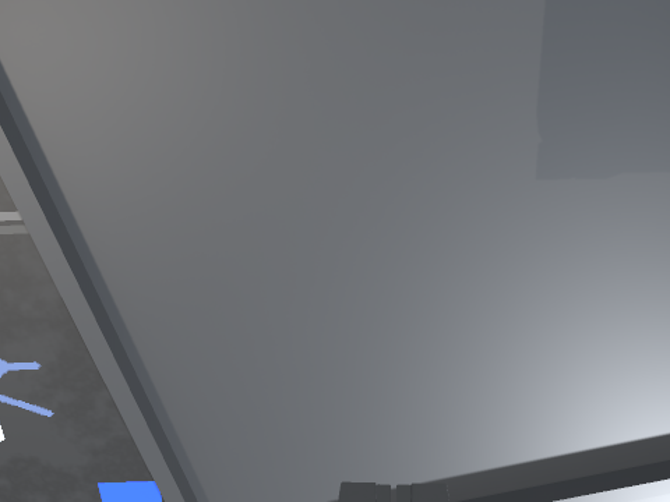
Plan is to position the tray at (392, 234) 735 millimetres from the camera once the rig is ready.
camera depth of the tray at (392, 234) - 233 millimetres
